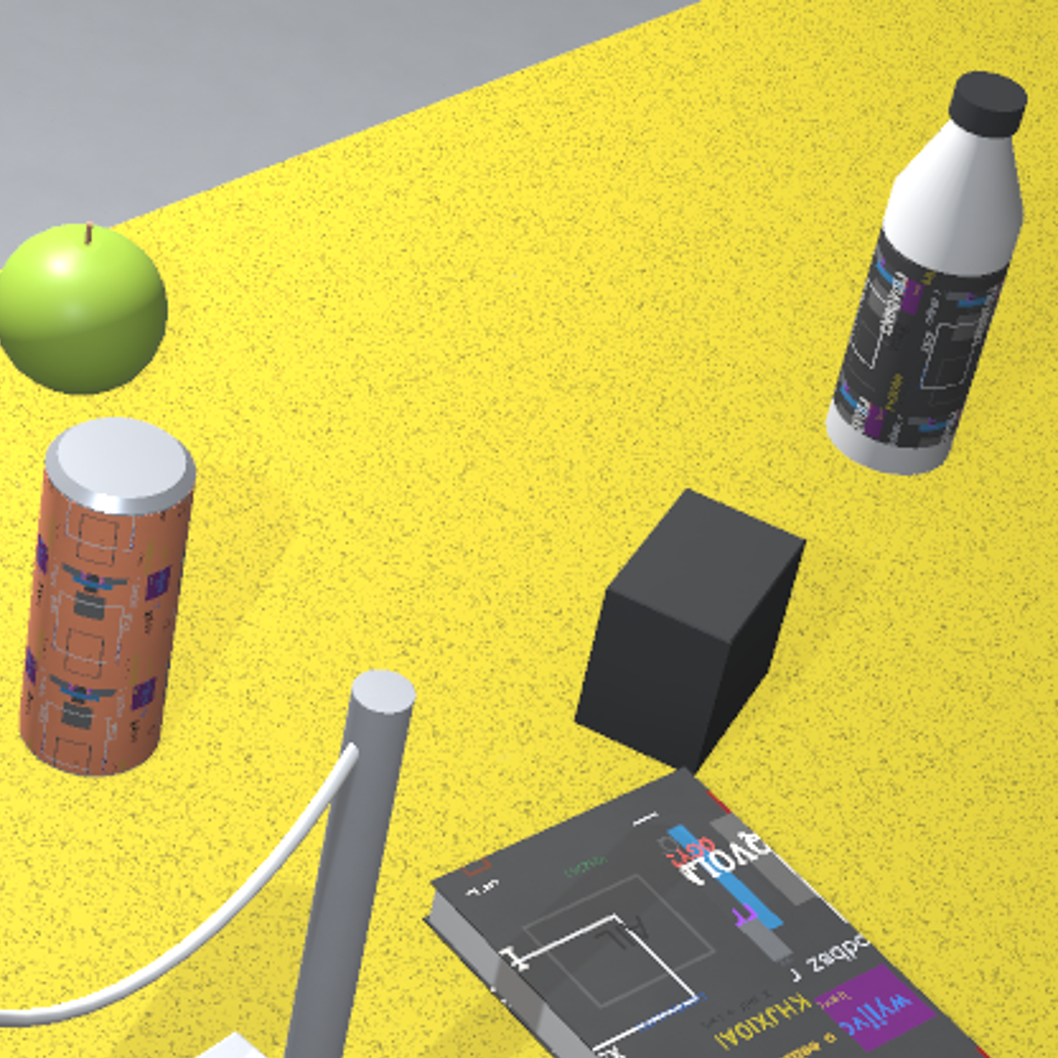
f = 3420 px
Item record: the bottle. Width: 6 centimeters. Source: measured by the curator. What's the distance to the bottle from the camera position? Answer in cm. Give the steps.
Real span = 6.0 cm (from the question)
Edges: (876, 254), (1000, 290)
Span in the image = sqrt((1000 - 876)^2 + (290 - 254)^2) = 129 px
Depth = focal length * real span / span in the image = 3420 * 6.0 / 129 = 159.1 cm
